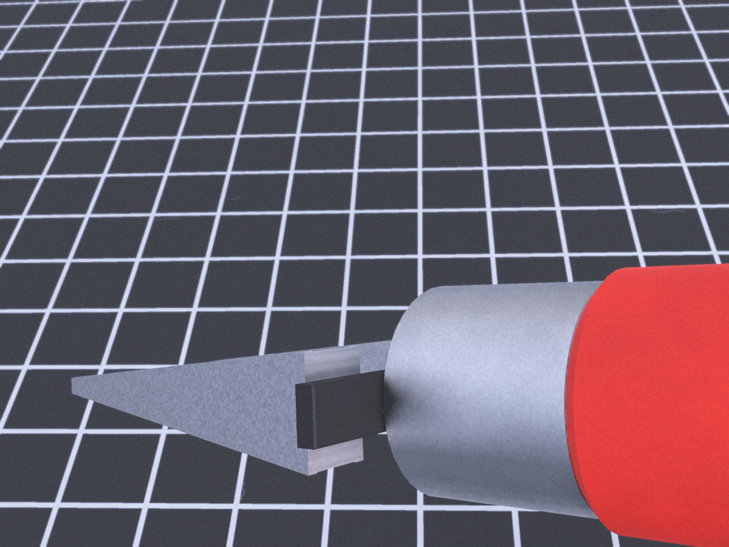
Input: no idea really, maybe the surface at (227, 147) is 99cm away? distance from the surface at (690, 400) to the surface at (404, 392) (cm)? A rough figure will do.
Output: 7
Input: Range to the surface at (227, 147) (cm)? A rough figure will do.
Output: 78
